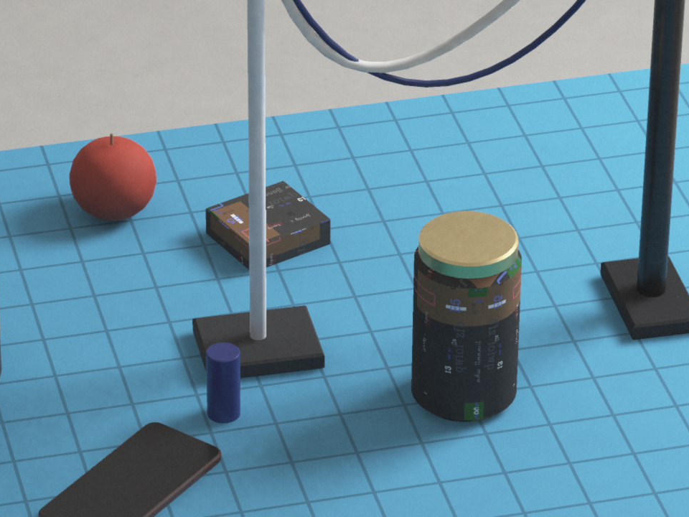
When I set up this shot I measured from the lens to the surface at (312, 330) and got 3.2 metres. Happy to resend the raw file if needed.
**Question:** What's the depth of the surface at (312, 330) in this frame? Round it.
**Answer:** 3.2 metres

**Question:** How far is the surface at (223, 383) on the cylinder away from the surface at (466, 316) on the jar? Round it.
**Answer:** 0.2 metres

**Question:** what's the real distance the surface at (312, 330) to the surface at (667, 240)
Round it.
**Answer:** 0.3 metres

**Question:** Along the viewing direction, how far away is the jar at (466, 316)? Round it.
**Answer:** 3.1 metres

